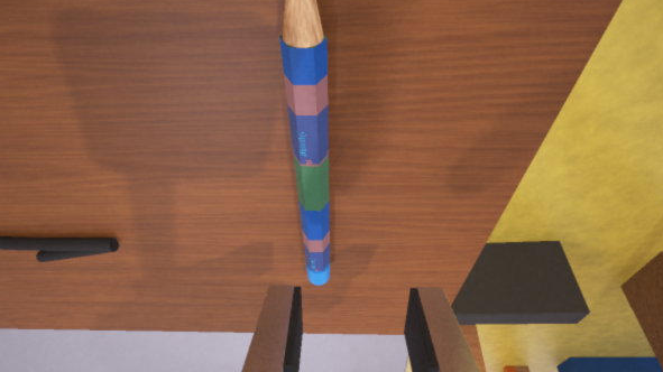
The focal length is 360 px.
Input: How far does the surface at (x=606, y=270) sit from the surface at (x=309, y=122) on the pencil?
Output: 70 in.
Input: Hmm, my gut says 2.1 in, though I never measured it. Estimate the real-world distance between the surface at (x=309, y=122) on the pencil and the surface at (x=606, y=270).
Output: 70 in.
